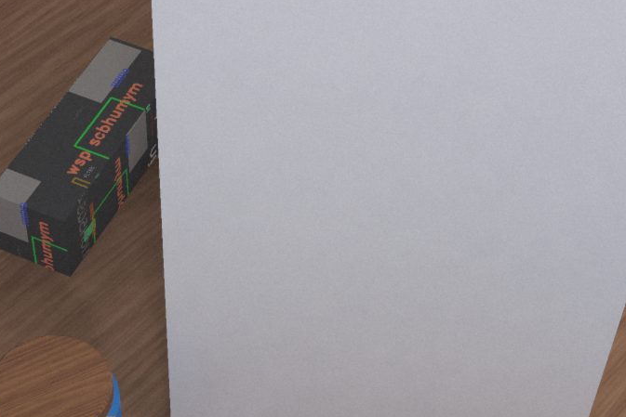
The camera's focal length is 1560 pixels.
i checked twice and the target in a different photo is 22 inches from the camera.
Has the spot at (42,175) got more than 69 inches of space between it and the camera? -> Nope.
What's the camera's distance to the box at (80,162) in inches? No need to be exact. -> 49
